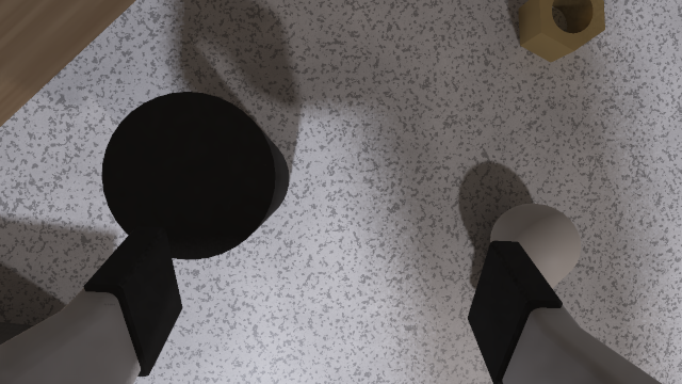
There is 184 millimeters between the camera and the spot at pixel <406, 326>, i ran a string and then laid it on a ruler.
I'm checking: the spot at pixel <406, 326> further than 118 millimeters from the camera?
Yes.
